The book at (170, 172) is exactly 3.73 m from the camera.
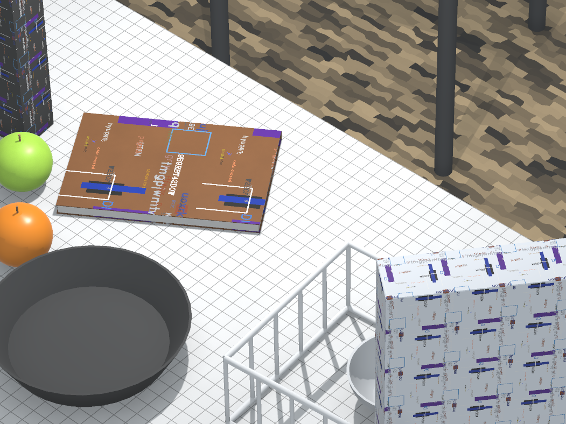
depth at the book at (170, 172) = 3.73 m
